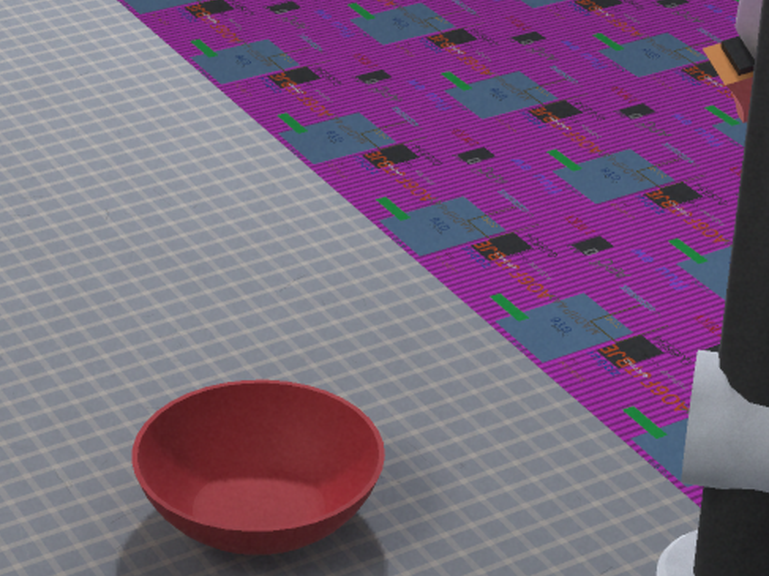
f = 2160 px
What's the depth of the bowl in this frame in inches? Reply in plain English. The bowl is at a depth of 46 inches.
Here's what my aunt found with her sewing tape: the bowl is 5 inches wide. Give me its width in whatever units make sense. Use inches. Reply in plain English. The physical width of the bowl comes out to 5 inches.
